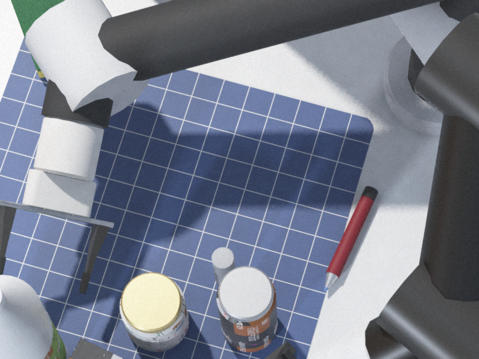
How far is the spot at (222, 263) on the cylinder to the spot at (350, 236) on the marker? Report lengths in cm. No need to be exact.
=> 16 centimeters.
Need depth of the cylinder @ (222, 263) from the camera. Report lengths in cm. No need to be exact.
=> 198 centimeters.
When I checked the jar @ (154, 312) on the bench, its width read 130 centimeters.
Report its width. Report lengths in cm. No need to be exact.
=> Roughly 7 centimeters. The 130 centimeters figure must have the wrong number or unit.
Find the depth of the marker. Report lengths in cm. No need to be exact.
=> 205 centimeters.
